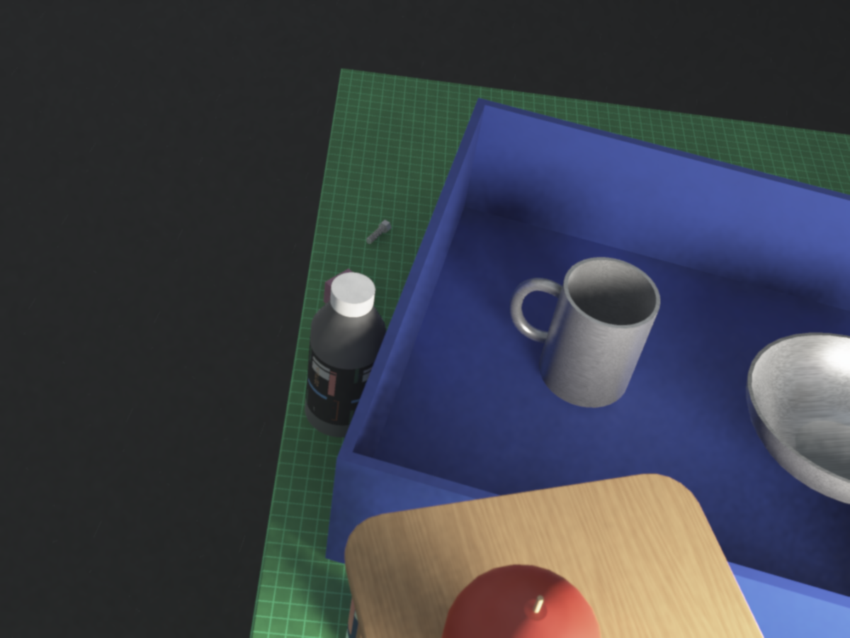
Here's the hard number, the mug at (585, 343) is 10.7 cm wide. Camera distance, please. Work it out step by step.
Physical size ≈ 10.7 cm (given)
Opposite edges: (540, 356), (659, 295)
Size in pixels = √((659 - 540)² + (356 - 295)²) = 134 px
Focal length ≈ 1120 px
Distance from the camera = focal length × physical size / size in pixels = 1120 × 10.7 / 134 = 89.4 cm
